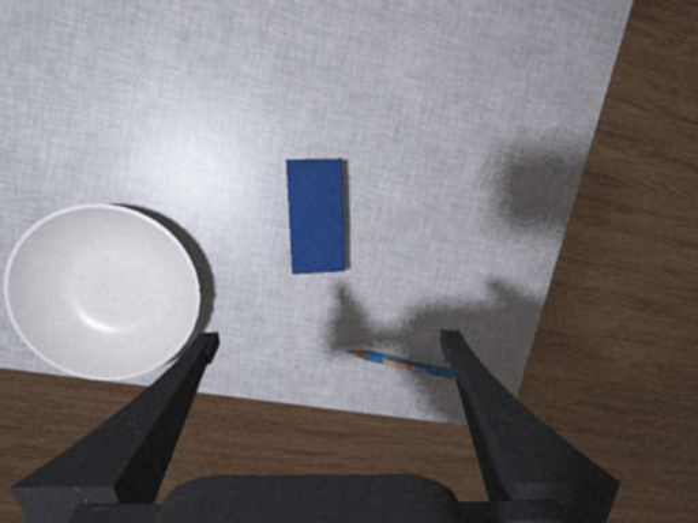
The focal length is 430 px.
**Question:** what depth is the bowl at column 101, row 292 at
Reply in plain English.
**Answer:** Estimated at 15.2 inches.

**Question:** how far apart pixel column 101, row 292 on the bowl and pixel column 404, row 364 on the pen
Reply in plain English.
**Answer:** They're about 11.6 inches apart.

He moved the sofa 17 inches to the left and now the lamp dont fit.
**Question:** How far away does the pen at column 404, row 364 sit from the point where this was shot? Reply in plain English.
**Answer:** The camera is 17.2 inches from the pen at column 404, row 364.

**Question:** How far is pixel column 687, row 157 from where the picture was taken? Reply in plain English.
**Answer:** The depth is 57.8 inches.

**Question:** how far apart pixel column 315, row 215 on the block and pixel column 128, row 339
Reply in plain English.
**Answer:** They're about 8.2 inches apart.

